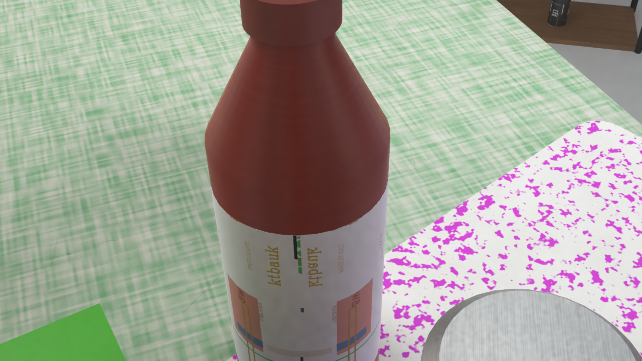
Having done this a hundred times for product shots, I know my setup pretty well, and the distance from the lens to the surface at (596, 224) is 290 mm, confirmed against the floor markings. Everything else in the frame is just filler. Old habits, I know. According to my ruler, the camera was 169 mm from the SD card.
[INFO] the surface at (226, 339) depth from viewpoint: 253 mm
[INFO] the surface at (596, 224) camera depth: 290 mm
